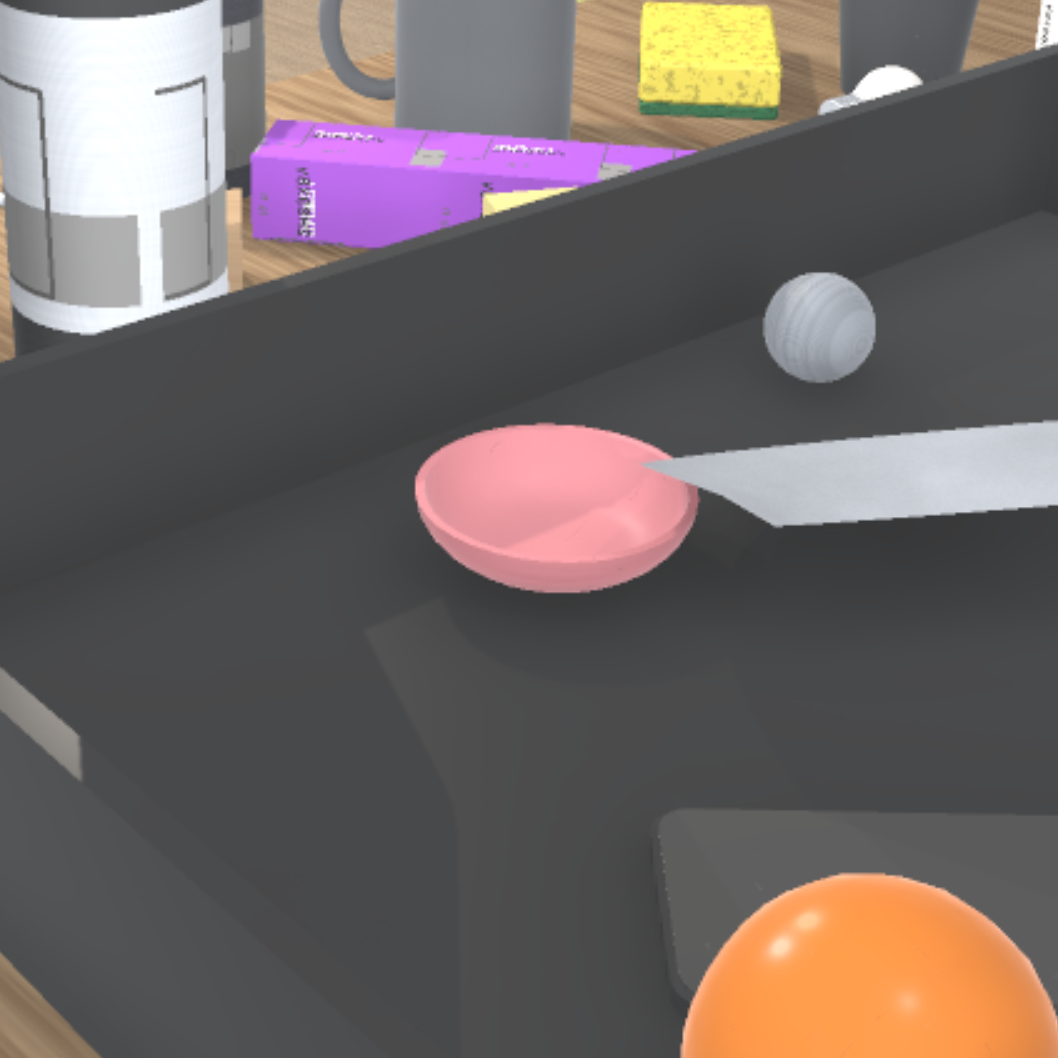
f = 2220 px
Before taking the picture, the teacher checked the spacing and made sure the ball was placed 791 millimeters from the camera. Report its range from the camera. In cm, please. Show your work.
Distance ≈ 79.1 cm (from the question)
Answer: 79.1 cm
